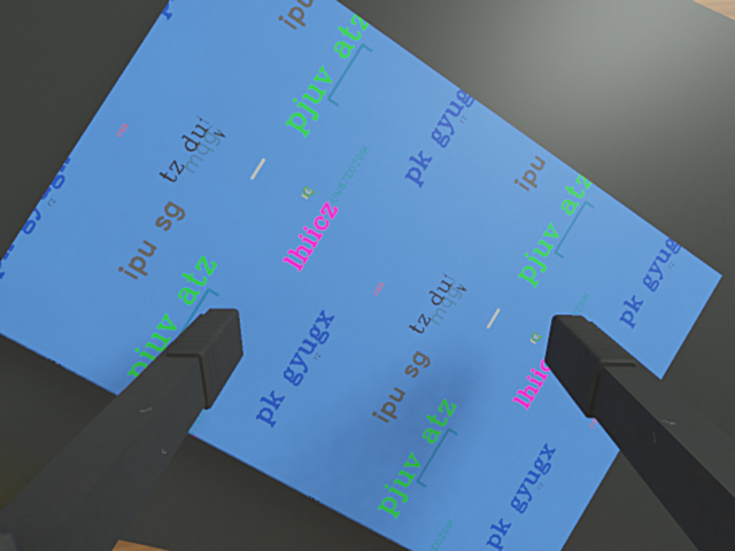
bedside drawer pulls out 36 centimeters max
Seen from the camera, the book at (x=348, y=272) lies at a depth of 13 centimeters.
